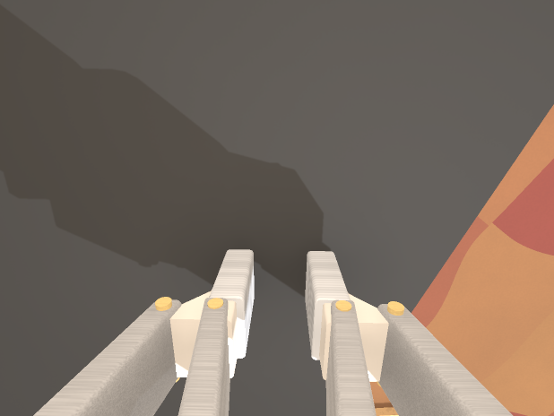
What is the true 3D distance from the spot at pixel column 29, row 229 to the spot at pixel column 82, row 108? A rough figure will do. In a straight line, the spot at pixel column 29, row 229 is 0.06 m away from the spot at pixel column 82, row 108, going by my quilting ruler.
0.06 m.
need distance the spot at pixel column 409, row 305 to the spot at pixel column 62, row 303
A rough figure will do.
0.16 m.
